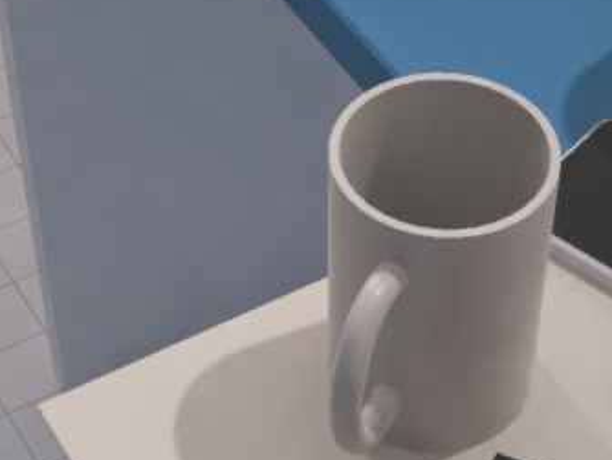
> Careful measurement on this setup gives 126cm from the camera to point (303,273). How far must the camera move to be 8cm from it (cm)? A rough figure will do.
118cm
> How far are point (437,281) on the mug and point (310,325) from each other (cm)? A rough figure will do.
9cm
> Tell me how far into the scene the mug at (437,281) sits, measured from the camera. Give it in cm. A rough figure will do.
47cm
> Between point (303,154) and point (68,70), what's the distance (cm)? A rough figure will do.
20cm
